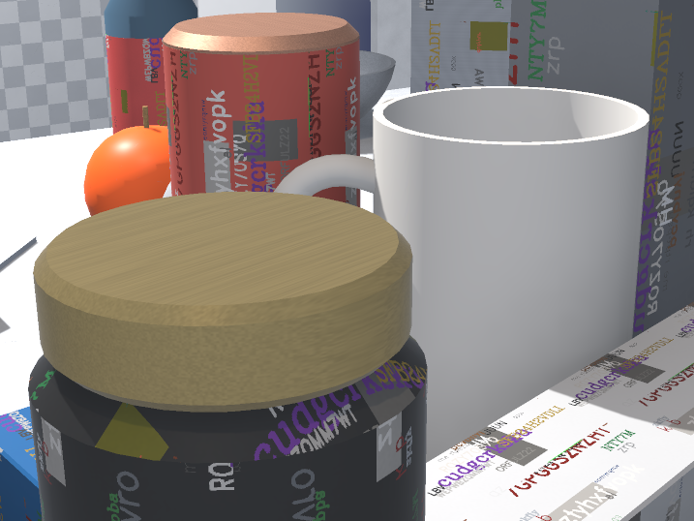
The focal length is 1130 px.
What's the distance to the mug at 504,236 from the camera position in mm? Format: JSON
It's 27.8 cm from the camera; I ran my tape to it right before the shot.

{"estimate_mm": 278}

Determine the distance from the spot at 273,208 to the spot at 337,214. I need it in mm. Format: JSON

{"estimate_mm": 10}

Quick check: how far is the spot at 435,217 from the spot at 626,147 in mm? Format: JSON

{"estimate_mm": 50}

